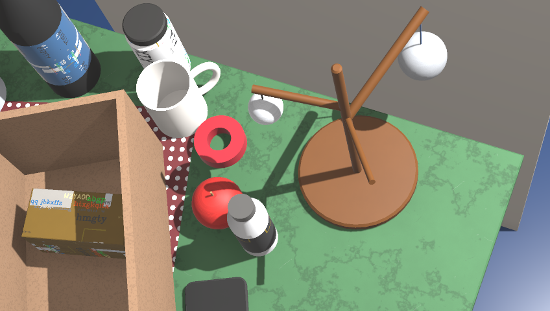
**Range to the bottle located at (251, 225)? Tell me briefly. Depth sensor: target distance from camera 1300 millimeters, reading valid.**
1300 millimeters, as you mentioned.

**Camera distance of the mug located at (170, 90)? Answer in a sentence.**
The depth is 1523 millimeters.

